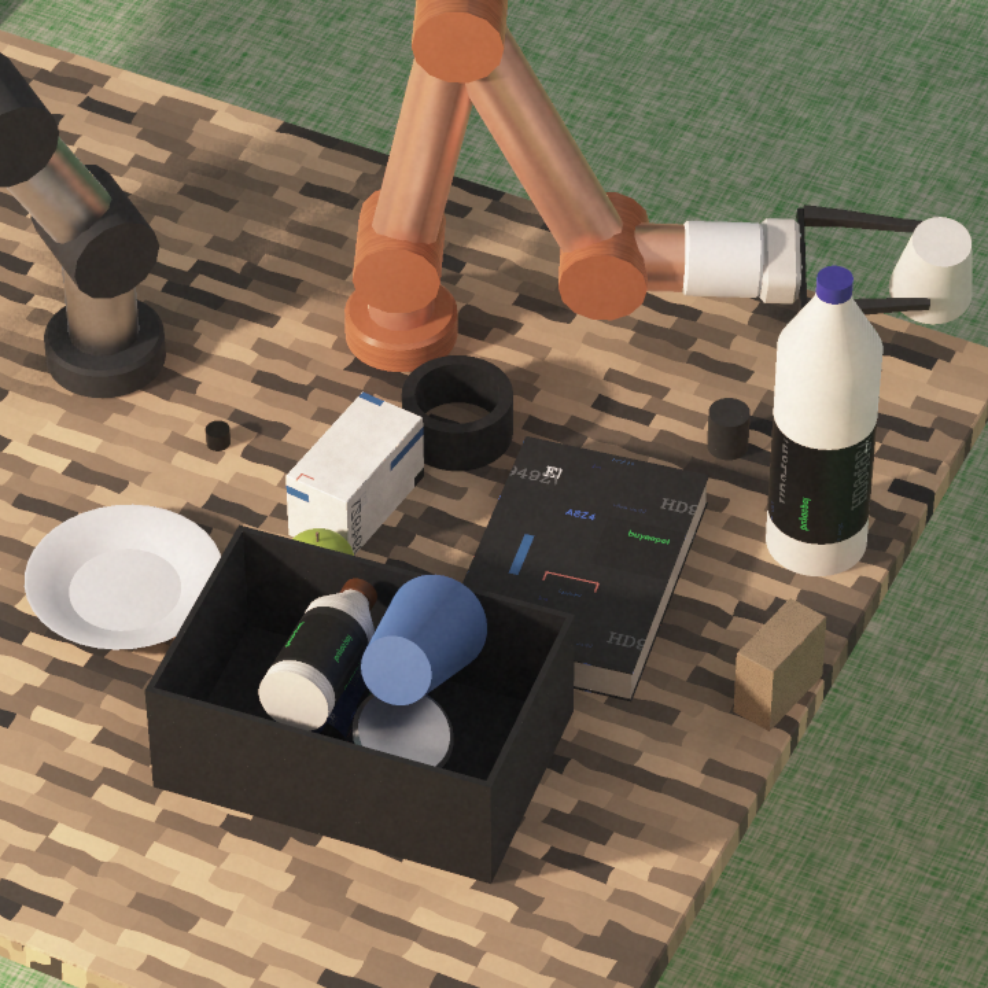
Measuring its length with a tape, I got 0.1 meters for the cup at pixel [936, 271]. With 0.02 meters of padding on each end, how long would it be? 0.14 meters.
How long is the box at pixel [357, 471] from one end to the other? 0.14 meters.
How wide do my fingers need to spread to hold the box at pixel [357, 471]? 0.1 meters.
